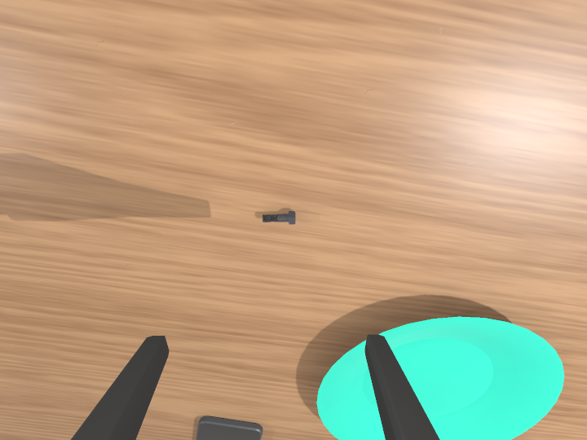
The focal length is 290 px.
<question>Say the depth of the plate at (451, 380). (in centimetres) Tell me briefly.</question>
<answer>Looks like 29.2 cm.</answer>
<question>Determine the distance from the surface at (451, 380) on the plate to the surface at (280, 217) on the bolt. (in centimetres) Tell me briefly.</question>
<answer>Around 25.1 cm, point to point.</answer>
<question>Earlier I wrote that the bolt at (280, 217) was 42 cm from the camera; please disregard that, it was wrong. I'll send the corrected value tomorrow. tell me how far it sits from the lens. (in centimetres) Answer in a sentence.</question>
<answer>I'd say 20.7 cm.</answer>
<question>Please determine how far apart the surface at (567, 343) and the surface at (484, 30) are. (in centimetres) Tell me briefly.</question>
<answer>Straight line: 28.8 cm.</answer>
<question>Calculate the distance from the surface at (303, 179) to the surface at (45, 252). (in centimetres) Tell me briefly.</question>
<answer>approx 22 cm</answer>
